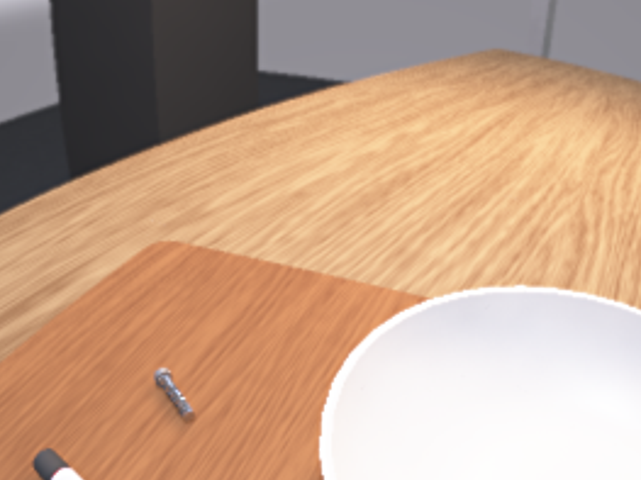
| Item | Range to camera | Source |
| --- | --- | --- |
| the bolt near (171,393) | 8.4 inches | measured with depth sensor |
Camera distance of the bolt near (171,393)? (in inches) 8.4
